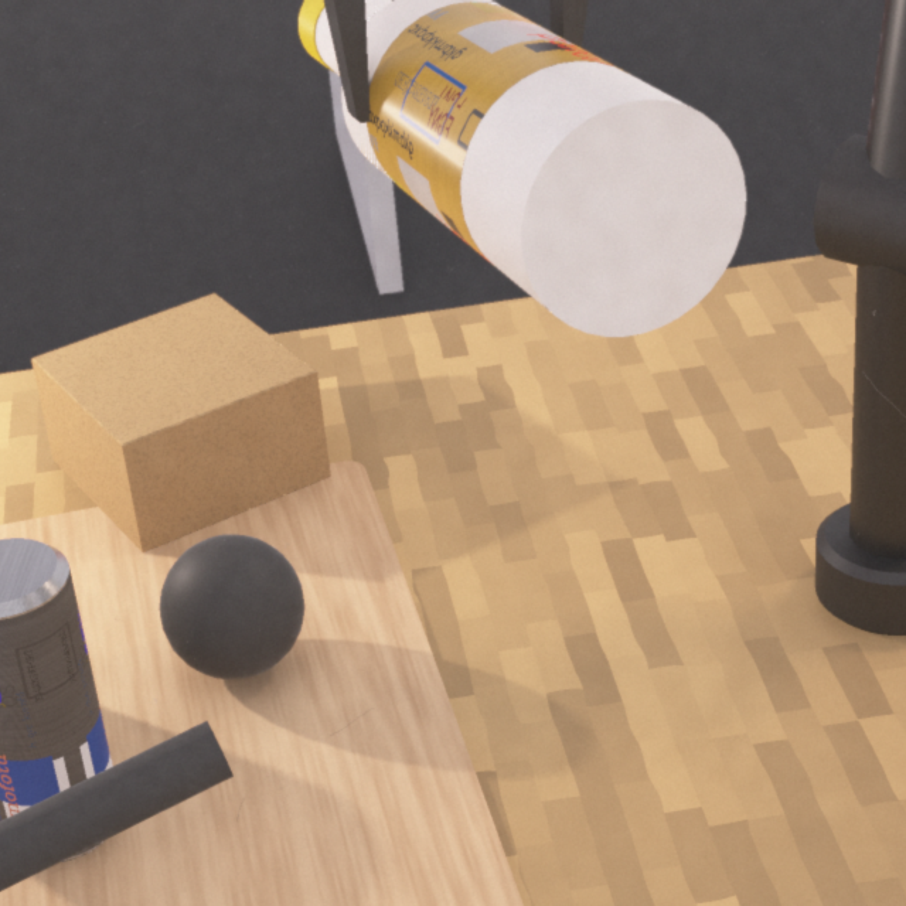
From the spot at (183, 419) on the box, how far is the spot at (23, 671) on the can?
Approx. 253 mm
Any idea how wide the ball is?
Approx. 65 mm
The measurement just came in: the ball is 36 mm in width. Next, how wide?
36 mm
